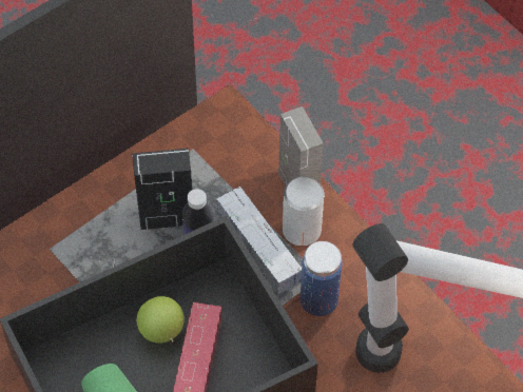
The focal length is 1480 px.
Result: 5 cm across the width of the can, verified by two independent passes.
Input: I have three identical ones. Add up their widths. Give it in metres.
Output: 0.15 meters
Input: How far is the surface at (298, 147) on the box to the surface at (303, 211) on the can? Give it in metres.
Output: ~0.08 meters
